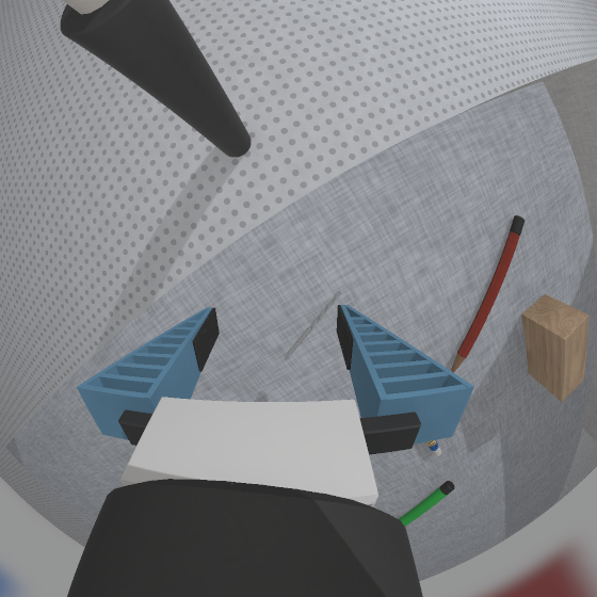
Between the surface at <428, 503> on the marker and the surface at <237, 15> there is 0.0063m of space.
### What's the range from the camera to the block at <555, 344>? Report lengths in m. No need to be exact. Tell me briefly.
About 0.16m from the camera.

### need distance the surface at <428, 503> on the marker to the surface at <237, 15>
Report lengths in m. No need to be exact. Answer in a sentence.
I think there's been a mix-up: it looks like 1.27m, not 0.0063m.

